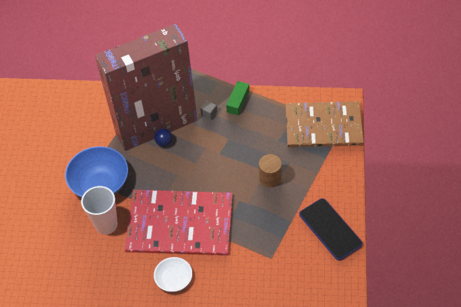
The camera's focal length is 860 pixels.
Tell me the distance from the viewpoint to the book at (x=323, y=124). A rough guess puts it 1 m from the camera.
around 2 m
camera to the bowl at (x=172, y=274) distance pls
around 1.8 m
